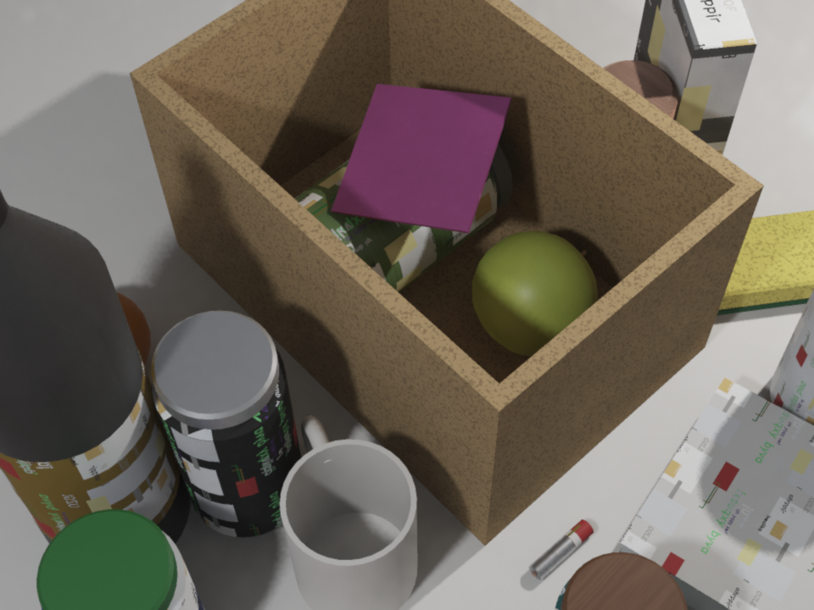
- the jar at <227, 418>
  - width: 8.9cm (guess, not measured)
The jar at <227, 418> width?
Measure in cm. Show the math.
Depth ≈ 66.9 cm
Edge pixels: (170, 446), (290, 401)
Size in the image = sqrt((290 - 170)^2 + (446 - 401)^2) = 128 px
Focal length ≈ 1270 px
Real size = depth * size in the image / focal length = 66.9 * 128 / 1270 = 6.7 cm
